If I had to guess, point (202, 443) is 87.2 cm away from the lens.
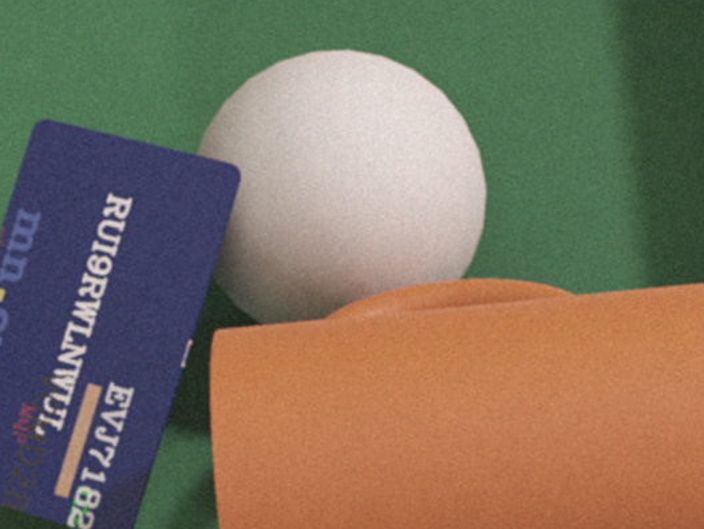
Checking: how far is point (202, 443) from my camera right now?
approx. 81.4 cm
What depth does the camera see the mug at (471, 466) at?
approx. 69 cm
